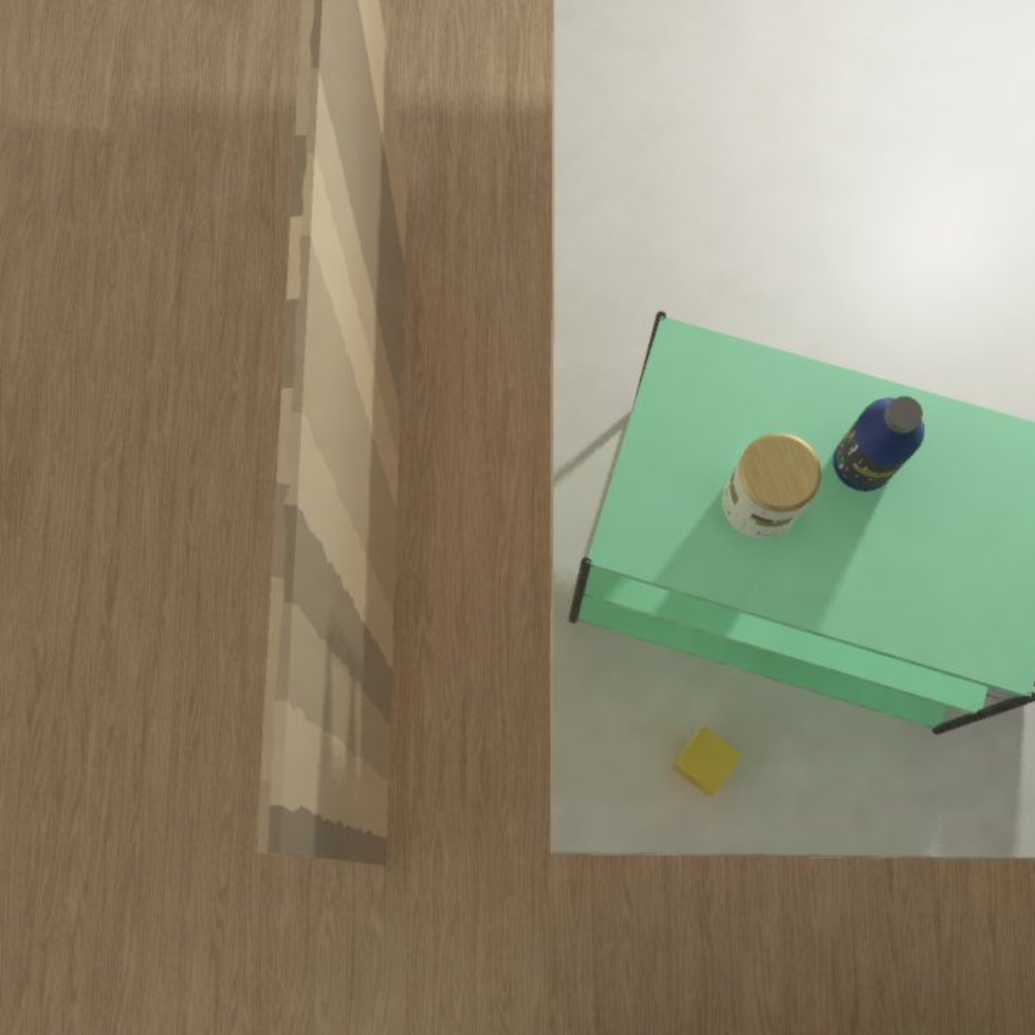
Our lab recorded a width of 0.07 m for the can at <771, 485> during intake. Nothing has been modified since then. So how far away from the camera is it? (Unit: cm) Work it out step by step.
Physical size ≈ 7.0 cm (given)
Edges: (738, 464), (803, 507)
Size in pixels = √((803 - 738)² + (507 - 464)²) = 78 px
Focal length ≈ 1400 px
Depth = focal length · physical size / size in pixels = 1400 · 7.0 / 78 = 125.6 cm
